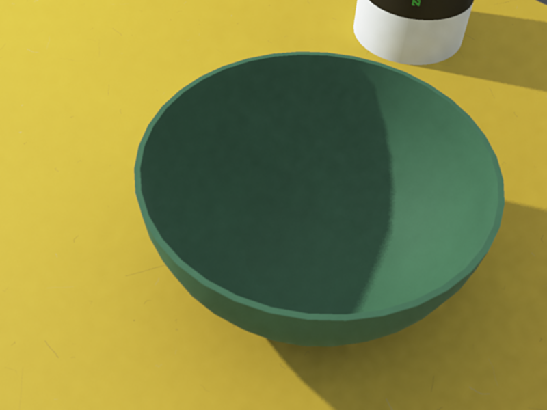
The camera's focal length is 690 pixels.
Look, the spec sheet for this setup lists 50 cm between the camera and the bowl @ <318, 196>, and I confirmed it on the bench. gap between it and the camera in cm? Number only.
50

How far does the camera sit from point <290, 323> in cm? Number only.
33.9

